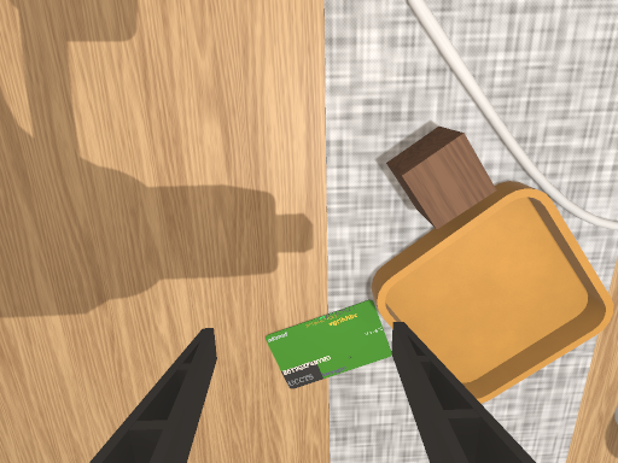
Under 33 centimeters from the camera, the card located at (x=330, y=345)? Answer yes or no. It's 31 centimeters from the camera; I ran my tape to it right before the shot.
yes

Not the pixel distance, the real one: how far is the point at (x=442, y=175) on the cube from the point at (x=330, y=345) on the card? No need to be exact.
around 16 centimeters

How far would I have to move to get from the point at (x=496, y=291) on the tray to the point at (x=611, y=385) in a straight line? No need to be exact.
around 15 centimeters

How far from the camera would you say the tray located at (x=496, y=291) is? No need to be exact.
around 30 centimeters

